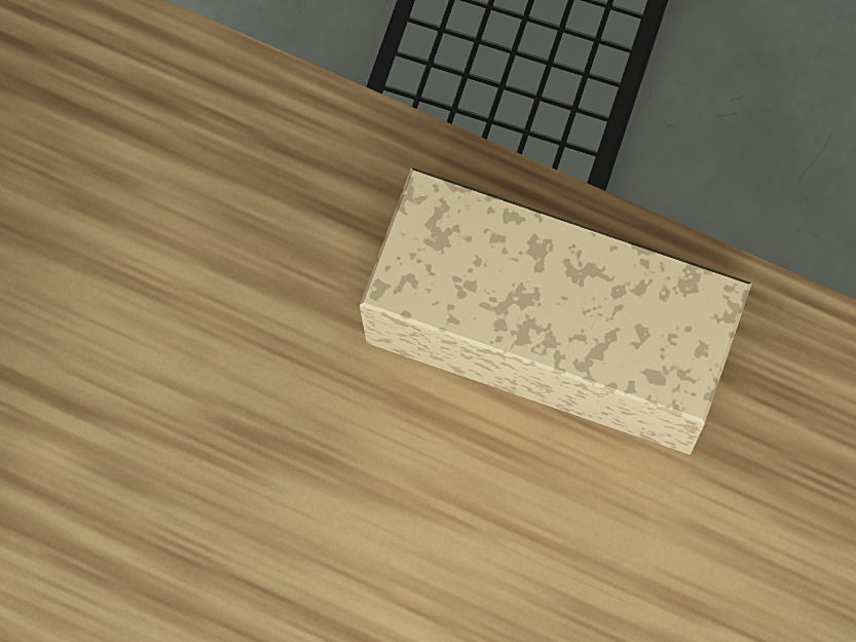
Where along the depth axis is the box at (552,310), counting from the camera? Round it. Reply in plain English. The depth of the box at (552,310) is 58 centimetres.
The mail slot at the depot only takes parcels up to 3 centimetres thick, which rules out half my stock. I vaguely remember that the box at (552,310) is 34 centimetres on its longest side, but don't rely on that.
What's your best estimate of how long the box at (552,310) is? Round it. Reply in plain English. Along its longest axis, the box at (552,310) measures 8 centimetres.
